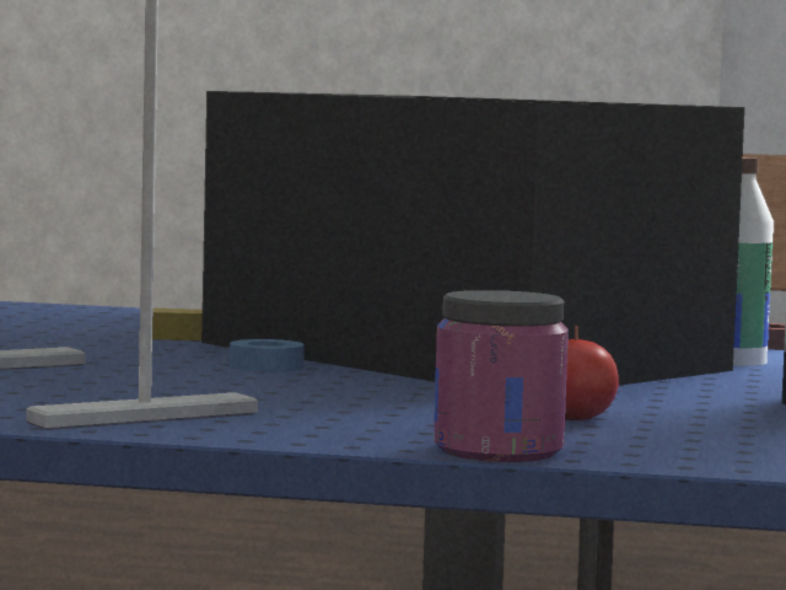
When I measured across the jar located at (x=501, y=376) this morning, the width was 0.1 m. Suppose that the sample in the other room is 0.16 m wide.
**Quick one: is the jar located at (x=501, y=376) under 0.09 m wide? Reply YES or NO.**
NO

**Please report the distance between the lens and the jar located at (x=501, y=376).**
1.61 m

